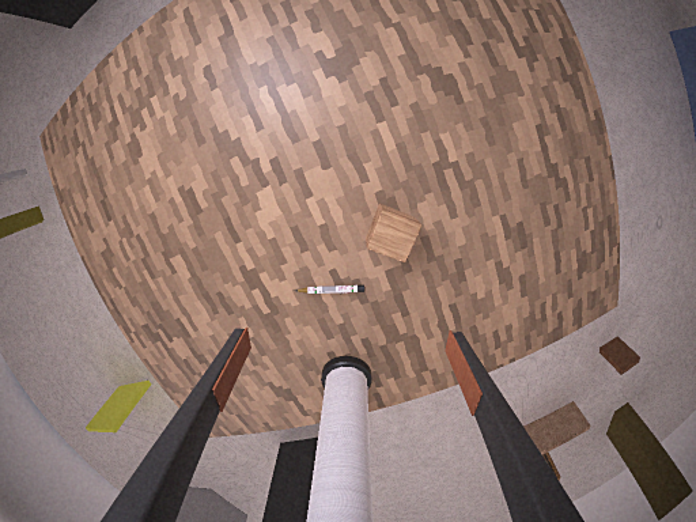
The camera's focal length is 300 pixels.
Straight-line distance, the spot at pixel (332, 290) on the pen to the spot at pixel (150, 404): 1834 millimeters.
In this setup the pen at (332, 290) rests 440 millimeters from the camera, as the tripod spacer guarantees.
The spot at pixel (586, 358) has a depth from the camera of 1242 millimeters.
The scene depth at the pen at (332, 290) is 440 millimeters.
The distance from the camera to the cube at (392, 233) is 363 millimeters.
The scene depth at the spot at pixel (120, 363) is 1346 millimeters.
